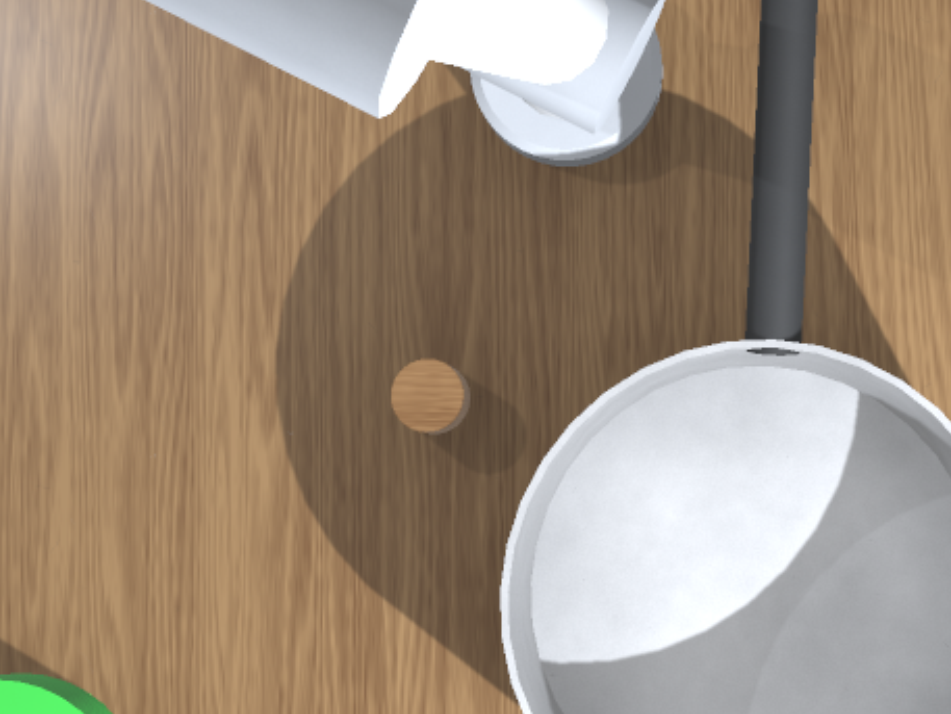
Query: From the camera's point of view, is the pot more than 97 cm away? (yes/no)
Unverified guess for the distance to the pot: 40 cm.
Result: Yes
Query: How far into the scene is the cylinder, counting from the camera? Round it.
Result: 131 cm
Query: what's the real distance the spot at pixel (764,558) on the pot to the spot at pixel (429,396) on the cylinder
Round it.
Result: 16 cm
